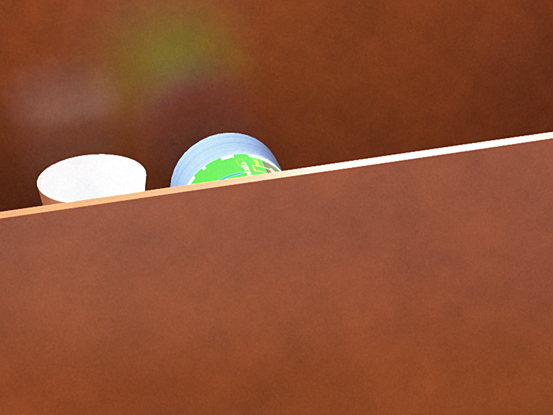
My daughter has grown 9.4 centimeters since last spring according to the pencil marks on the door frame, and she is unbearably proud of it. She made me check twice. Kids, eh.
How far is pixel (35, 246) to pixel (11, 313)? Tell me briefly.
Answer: They're about 4.6 centimeters apart.
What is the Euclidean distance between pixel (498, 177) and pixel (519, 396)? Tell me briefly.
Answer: Roughly 16.2 centimeters in a straight line.
